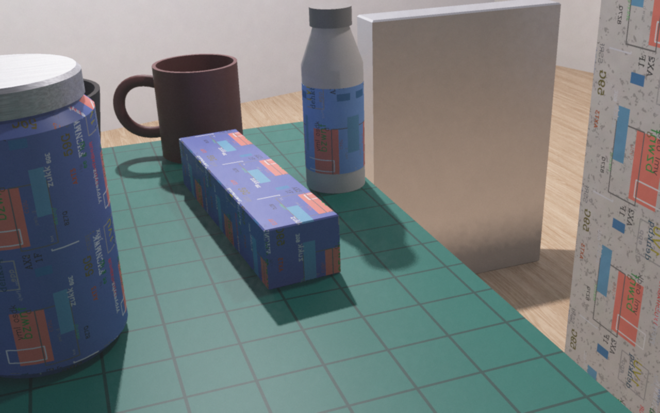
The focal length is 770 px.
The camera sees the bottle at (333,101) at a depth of 536 mm.
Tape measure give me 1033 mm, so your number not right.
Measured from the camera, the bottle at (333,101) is 1033 mm away.
